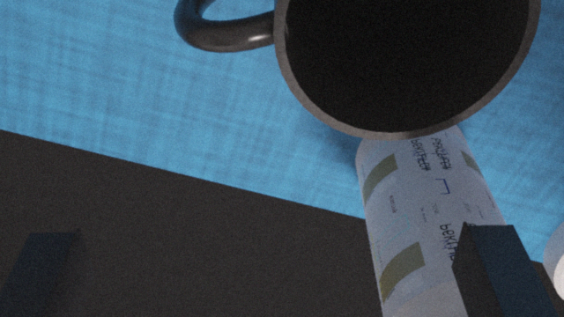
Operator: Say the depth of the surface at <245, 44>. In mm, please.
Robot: 161
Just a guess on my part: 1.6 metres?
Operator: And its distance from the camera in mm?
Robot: 161
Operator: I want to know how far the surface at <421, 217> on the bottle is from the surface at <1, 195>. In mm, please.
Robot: 1222
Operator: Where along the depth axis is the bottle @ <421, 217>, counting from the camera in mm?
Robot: 220
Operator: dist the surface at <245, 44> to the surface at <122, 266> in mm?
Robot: 1302
